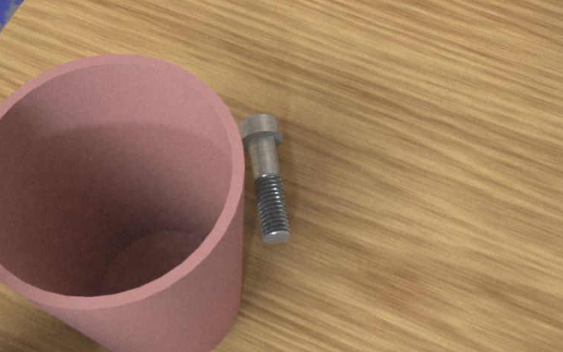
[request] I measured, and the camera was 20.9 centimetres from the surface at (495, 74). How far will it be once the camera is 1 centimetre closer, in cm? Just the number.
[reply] 19.9
